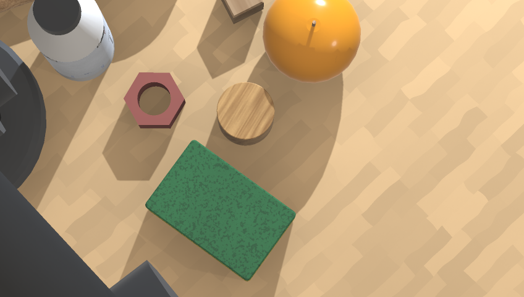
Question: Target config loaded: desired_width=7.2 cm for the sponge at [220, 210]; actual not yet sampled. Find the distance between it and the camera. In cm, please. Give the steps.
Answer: Physical size ≈ 5.9 cm
Opposite edges: (196, 244), (245, 176)
Size in pixels = sqrt((245 - 196)^2 + (244 - 176)^2) = 84 px
Focal length ≈ 1470 px
Distance from the camera = focal length * physical size / size in pixels = 1470 * 5.9 / 84 = 103.2 cm
